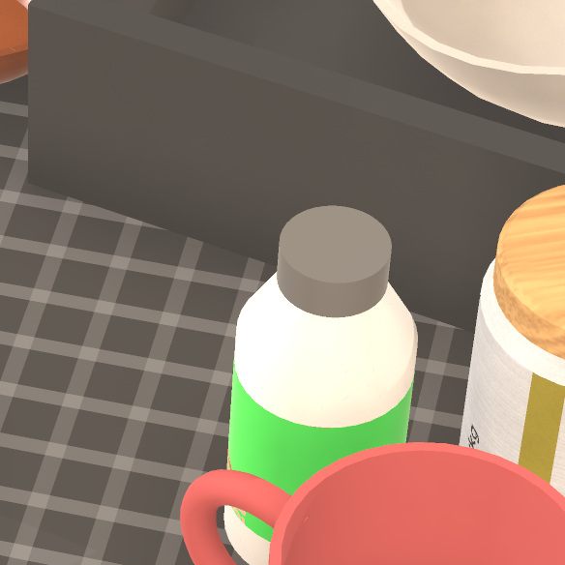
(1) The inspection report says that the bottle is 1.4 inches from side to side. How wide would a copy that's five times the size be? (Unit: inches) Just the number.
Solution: 7
